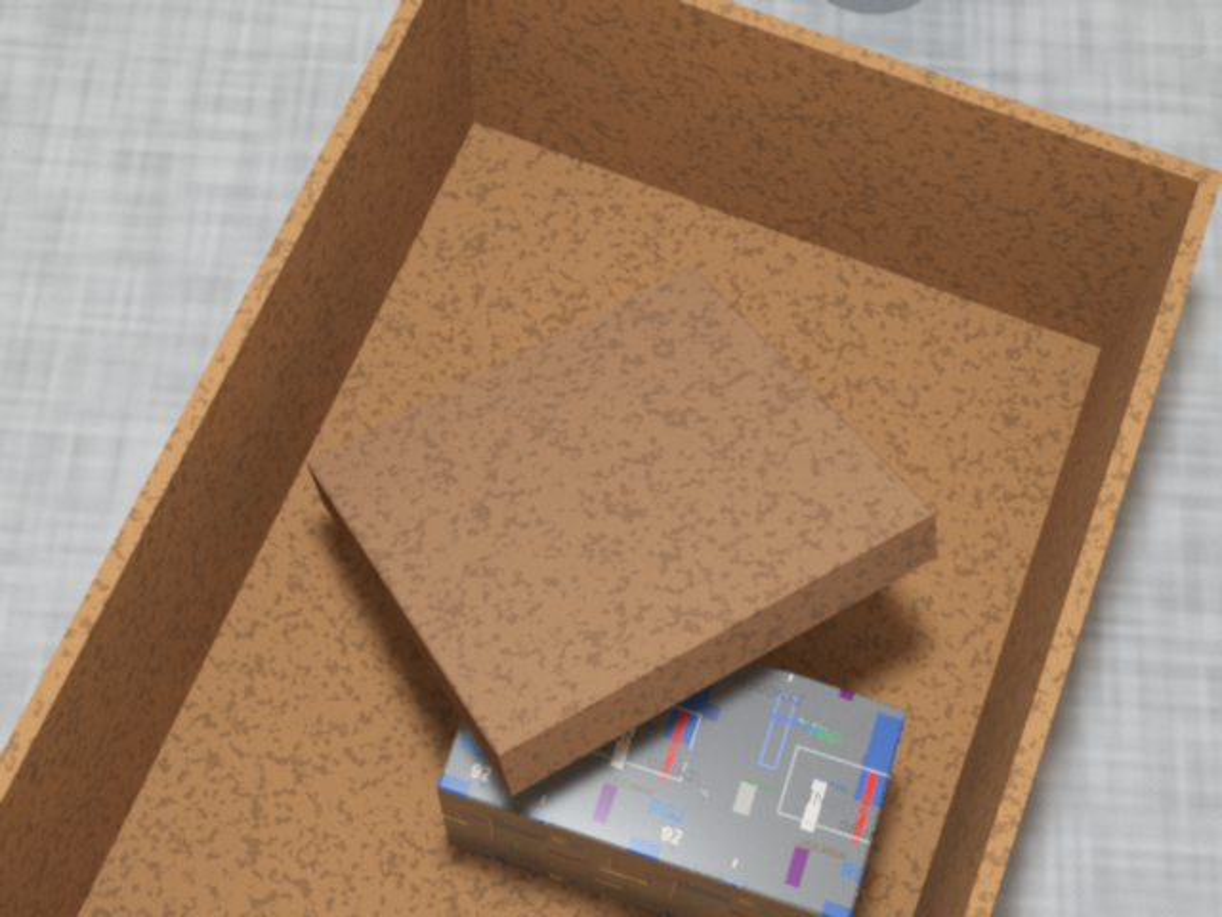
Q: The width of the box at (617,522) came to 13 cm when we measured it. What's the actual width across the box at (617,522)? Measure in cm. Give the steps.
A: Real size ≈ 13.0 cm, as given
So the width is 13.0 cm.
